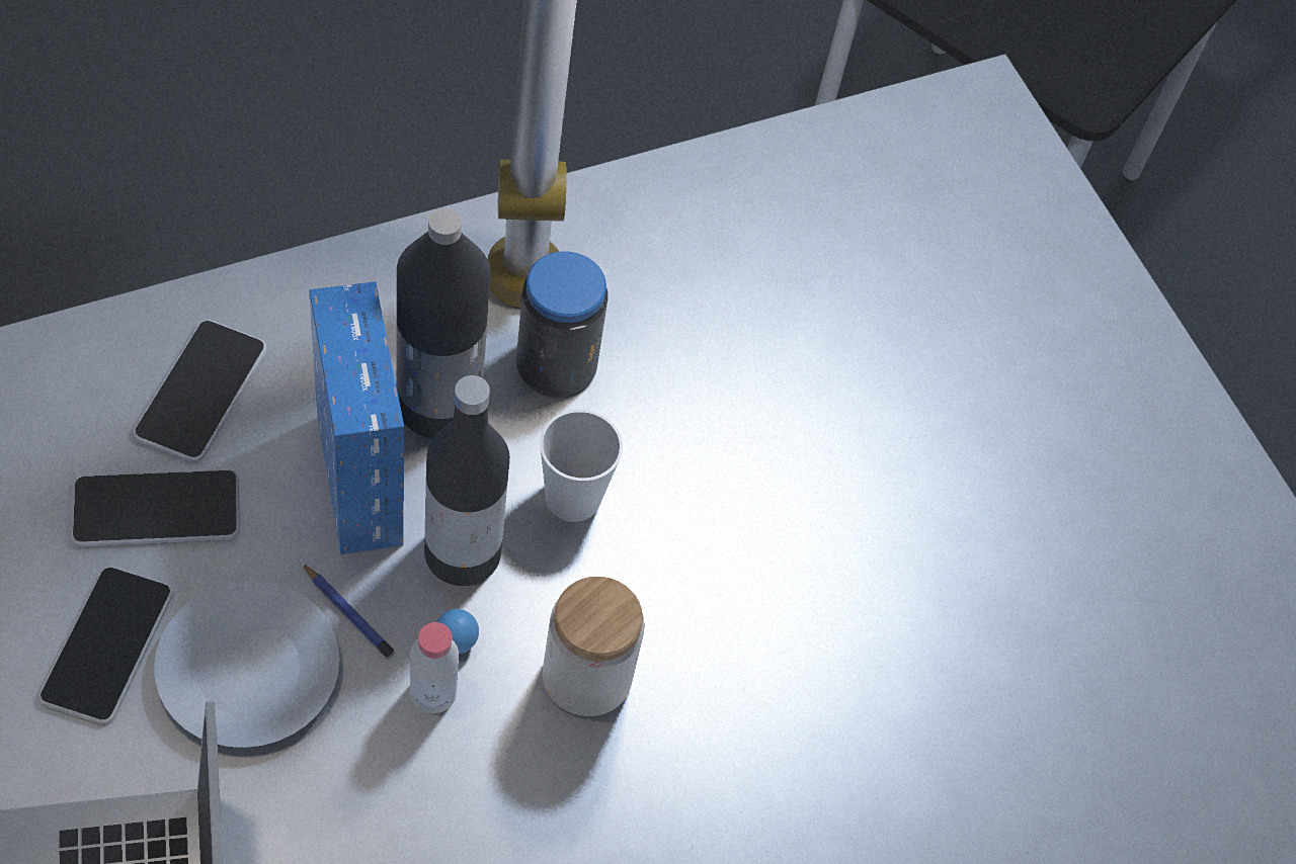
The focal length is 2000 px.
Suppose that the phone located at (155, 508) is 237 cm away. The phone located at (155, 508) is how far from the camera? 237 cm.
